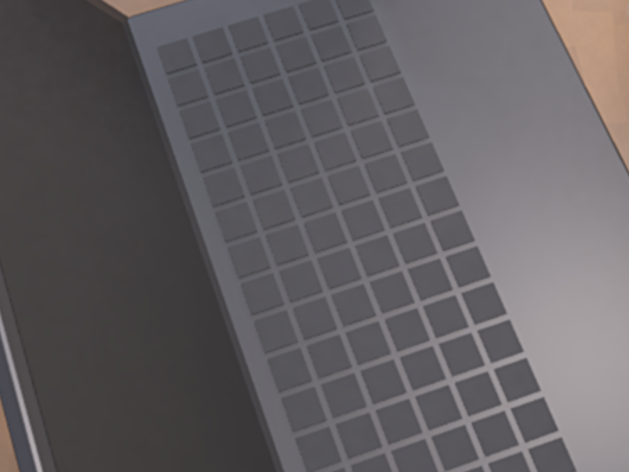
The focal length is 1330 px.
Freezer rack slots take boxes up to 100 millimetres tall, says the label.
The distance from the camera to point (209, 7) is 675 millimetres.
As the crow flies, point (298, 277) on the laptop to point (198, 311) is 59 millimetres.
